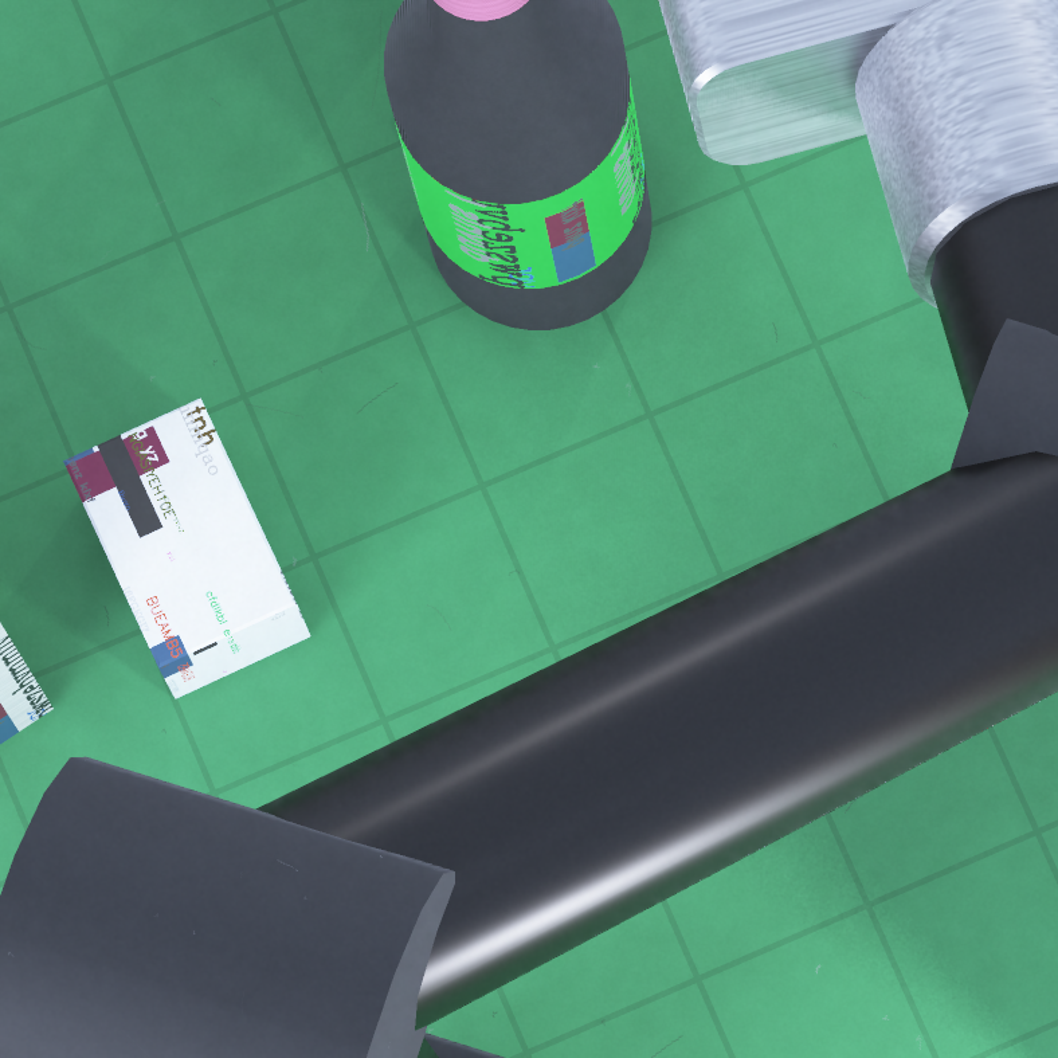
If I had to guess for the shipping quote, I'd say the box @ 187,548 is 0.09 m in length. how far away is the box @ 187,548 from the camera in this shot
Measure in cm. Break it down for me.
True size: about 6.9 cm
Endpoints: (132, 430), (242, 668)
Size in pixels = sqrt((242 - 132)^2 + (668 - 430)^2) = 262 px
Focal length: about 6630 px
Depth = focal length * true size / size in pixels = 6630 * 6.9 / 262 = 174.6 cm
